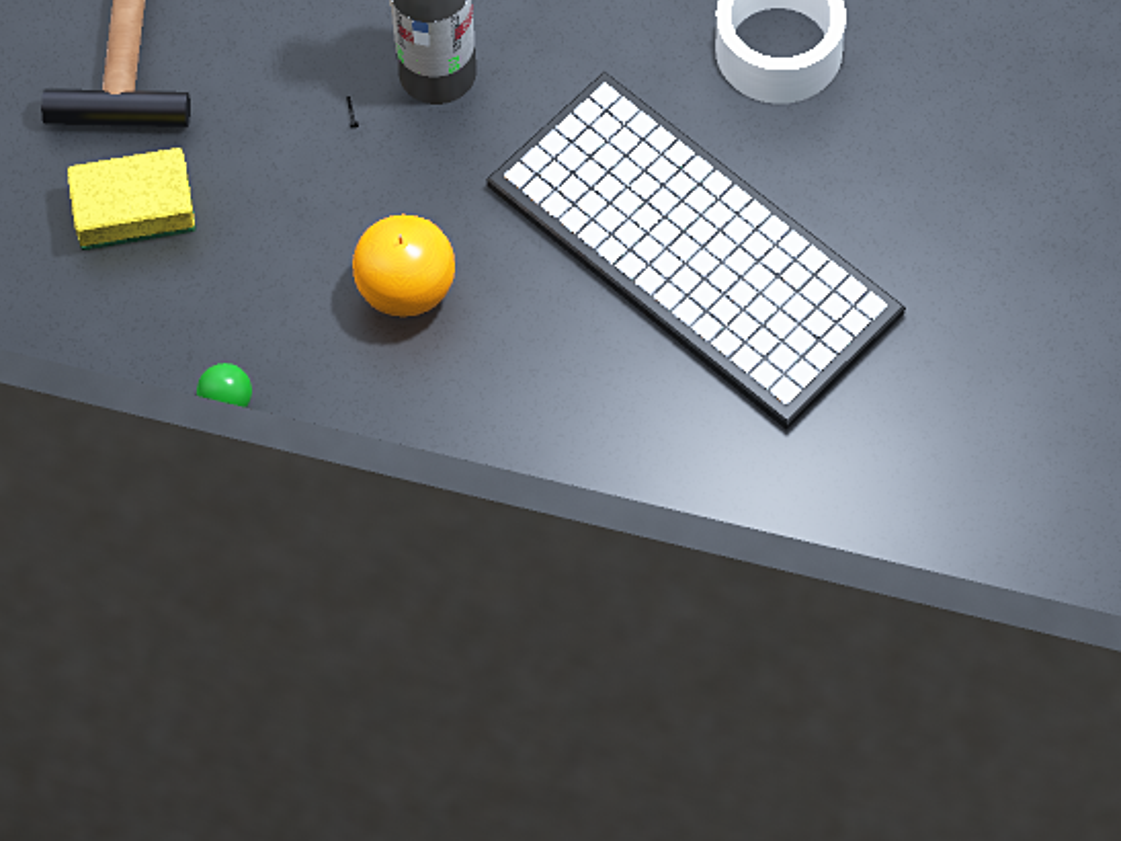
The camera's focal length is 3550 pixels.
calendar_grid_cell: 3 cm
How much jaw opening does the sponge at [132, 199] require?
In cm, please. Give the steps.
Distance ≈ 264.8 cm
Endpoints: (124, 159), (137, 240)
Size in pixels = √((137 − 124)² + (240 − 159)²) = 82 px
Actual size = distance × size in pixels / focal length = 264.8 × 82 / 3550 = 6.1 cm
